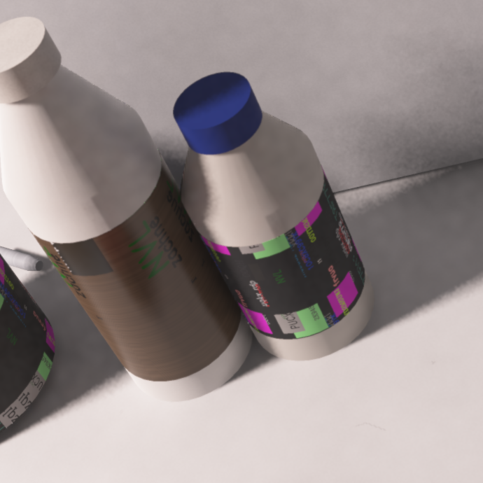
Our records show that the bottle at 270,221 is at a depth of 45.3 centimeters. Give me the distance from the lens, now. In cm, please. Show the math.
Distance ≈ 45.3 cm (given)
Answer: 45.3 cm
